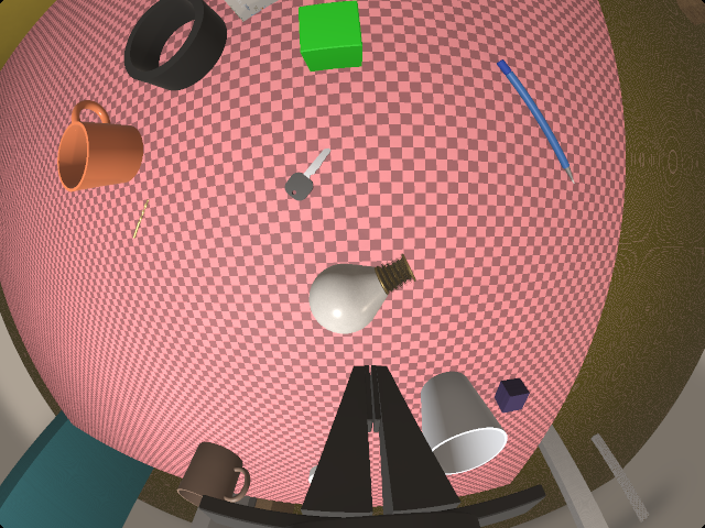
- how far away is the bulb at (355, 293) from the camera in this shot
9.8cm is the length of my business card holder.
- ~19.9cm
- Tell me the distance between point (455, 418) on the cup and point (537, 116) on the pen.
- ~29.3cm
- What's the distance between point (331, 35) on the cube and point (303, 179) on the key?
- ~12cm
